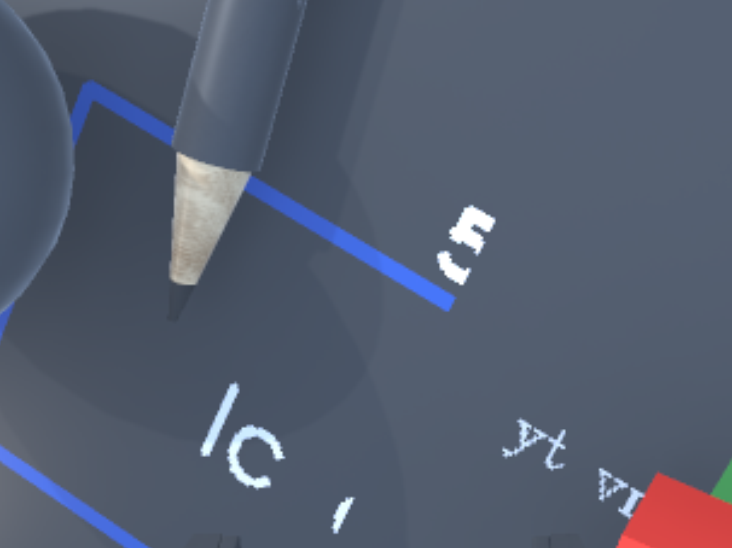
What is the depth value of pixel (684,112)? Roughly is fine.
14 cm
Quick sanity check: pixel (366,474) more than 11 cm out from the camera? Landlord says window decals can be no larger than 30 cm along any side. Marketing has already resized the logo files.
yep
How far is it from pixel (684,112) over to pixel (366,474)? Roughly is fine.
7 cm
